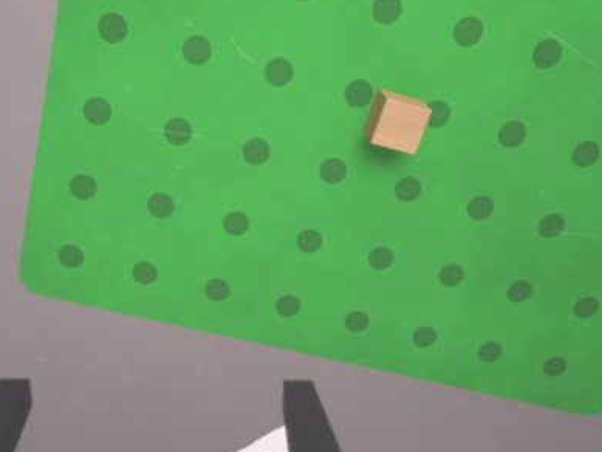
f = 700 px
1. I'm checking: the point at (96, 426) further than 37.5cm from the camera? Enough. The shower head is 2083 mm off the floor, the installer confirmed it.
Yep
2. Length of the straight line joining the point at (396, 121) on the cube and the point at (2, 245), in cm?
23.3cm
